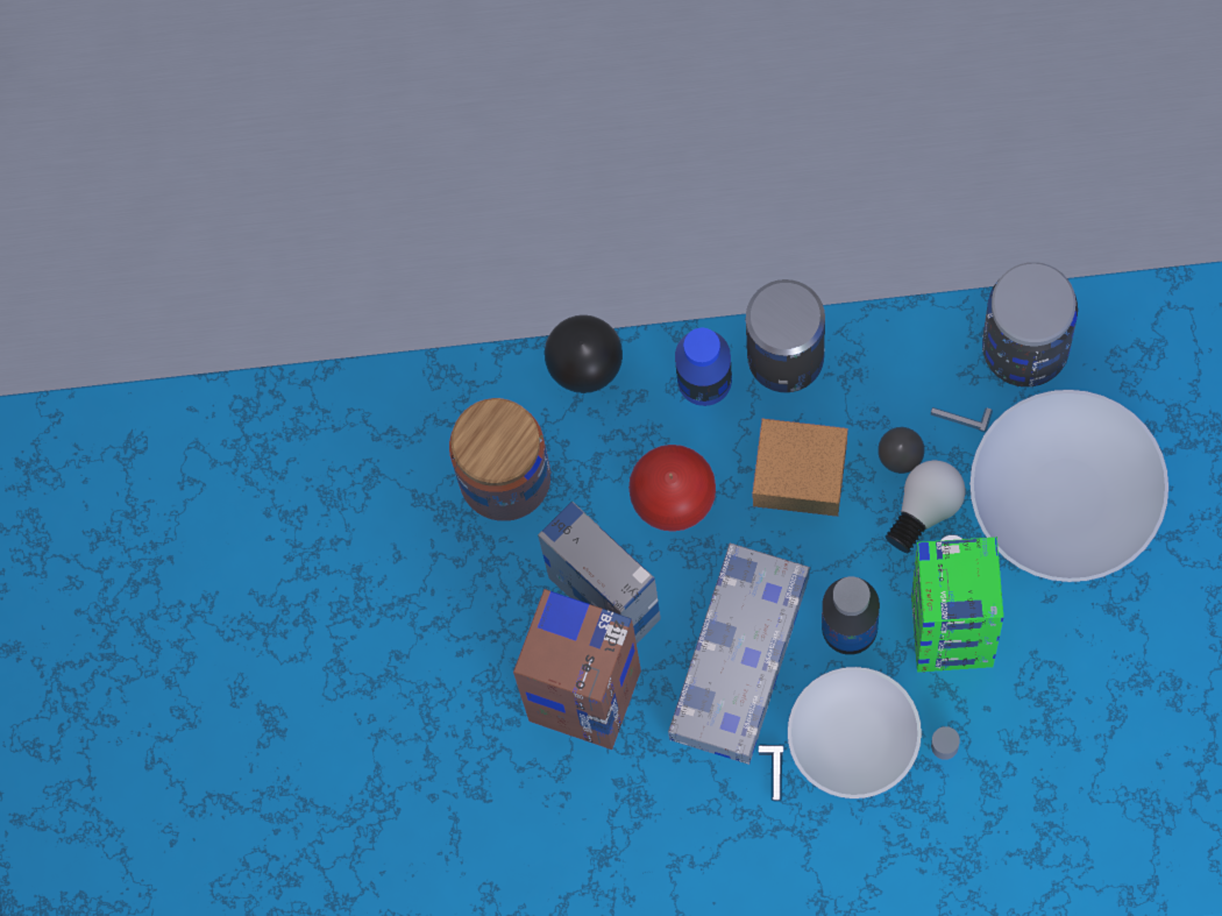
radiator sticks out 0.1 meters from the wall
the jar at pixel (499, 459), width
0.08 meters
